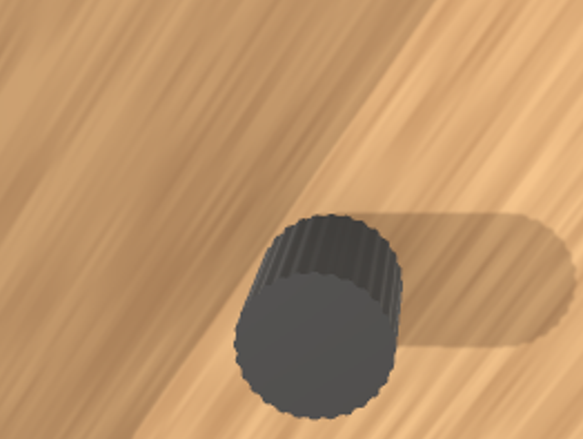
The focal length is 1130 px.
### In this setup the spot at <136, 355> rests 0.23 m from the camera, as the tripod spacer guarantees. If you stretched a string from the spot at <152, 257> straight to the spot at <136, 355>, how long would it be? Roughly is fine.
0.02 m.

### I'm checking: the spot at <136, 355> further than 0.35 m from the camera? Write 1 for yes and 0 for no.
0

